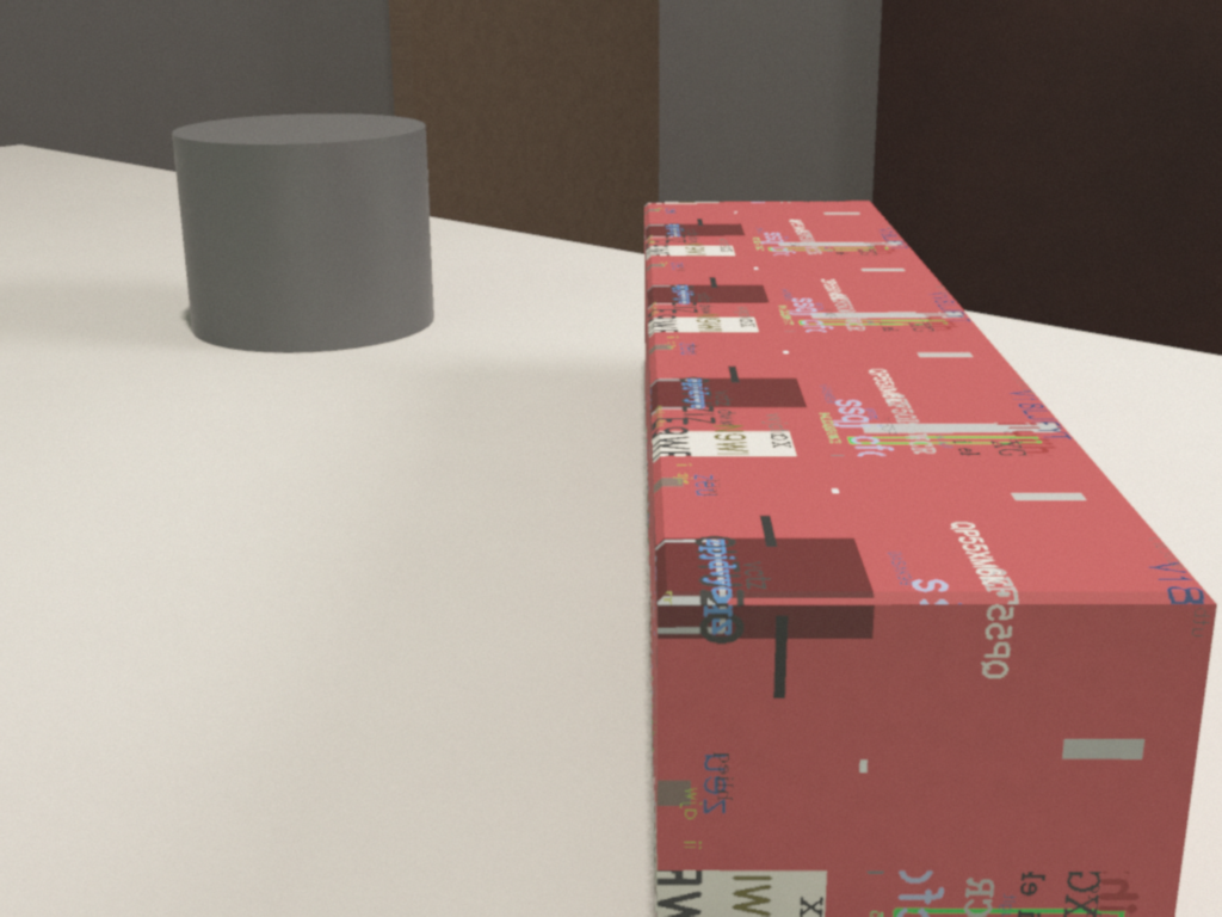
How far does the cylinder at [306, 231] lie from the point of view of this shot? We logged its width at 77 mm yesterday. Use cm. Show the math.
True span = 7.7 cm (as stated)
Opposite edges: (183, 239), (430, 227)
Span in pixels = sqrt((430 - 183)**2 + (239 - 227)**2) = 247 px
Focal length ~ 1520 px
Depth = focal length * true span / span in pixels = 1520 * 7.7 / 247 = 47.4 cm
